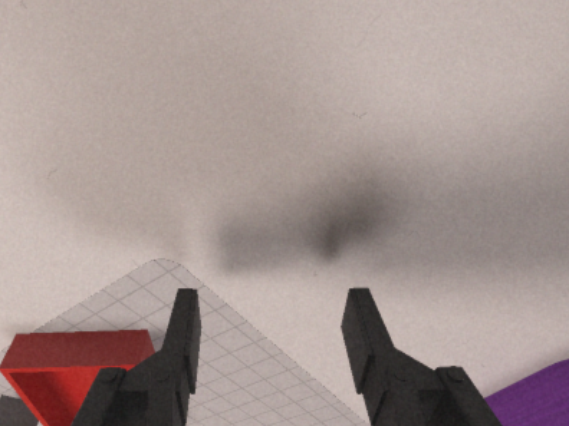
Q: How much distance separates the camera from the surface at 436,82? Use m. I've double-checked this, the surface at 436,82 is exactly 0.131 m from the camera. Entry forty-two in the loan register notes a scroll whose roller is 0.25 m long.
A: 0.131
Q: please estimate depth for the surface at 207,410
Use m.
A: 0.243
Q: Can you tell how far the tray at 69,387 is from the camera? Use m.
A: 0.214
